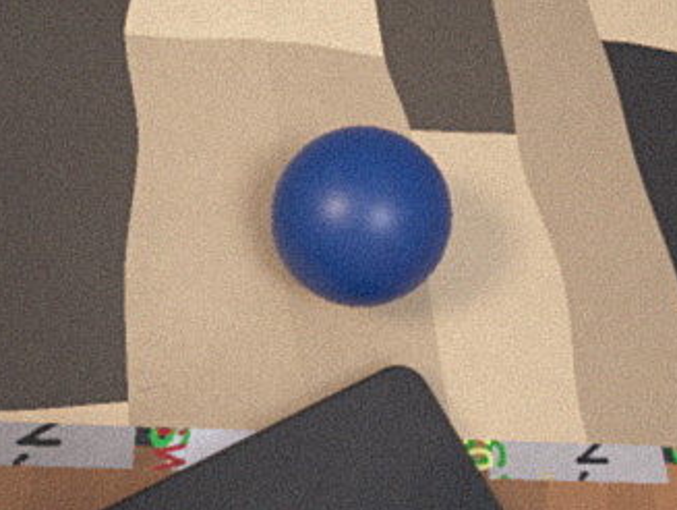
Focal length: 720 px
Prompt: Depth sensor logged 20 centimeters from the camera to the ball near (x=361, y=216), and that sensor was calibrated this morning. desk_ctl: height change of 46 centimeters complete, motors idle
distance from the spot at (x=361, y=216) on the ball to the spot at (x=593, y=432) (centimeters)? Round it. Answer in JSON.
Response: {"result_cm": 12}

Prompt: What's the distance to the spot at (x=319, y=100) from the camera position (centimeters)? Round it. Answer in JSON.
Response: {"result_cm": 28}

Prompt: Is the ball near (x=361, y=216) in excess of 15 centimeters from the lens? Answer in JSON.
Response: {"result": true}

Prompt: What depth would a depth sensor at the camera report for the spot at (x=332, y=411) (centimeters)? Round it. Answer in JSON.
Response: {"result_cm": 22}

